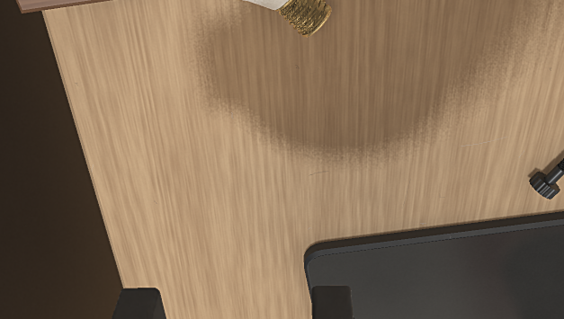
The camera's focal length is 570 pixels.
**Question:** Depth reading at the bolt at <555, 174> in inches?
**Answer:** ~9.1 in

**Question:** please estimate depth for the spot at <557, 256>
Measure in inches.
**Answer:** ~10.2 in

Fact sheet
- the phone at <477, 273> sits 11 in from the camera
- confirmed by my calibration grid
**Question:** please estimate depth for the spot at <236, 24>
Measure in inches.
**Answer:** ~8.5 in

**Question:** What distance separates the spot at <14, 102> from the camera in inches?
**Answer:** ~22.7 in

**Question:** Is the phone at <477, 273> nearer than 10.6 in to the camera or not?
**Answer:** no

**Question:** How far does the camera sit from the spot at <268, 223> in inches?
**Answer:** ~10.7 in

